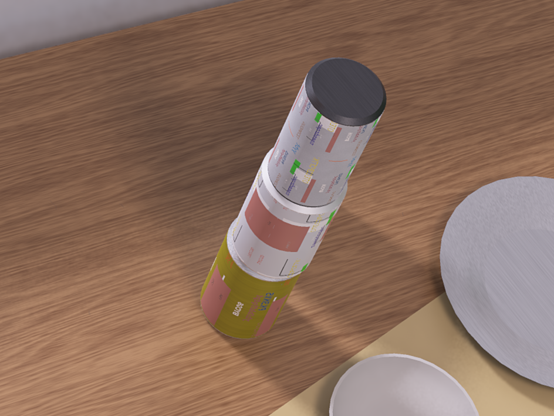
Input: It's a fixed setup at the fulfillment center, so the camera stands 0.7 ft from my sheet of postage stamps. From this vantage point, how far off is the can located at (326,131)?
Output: Somewhere near 4.9 ft.
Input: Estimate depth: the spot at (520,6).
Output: The camera is 6.8 ft from the spot at (520,6).
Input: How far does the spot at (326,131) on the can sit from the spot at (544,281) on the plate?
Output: About 1.5 ft apart.
